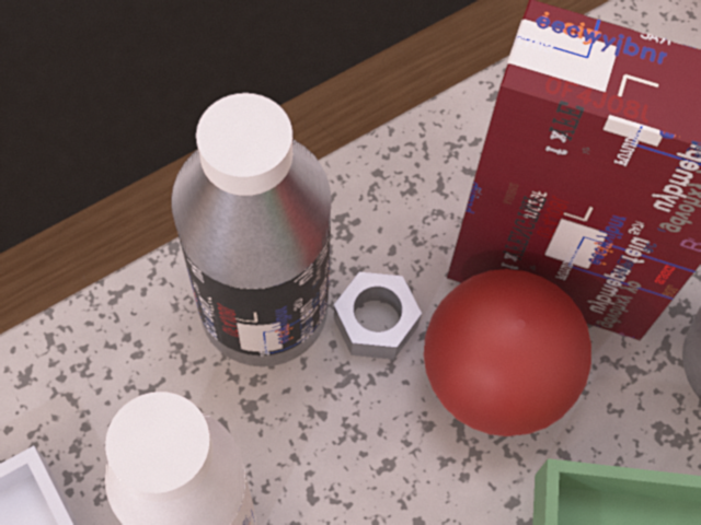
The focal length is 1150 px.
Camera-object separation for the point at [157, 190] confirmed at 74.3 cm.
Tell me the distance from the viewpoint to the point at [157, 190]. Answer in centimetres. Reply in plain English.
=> The distance between the lens and the point at [157, 190] is 74.3 cm.
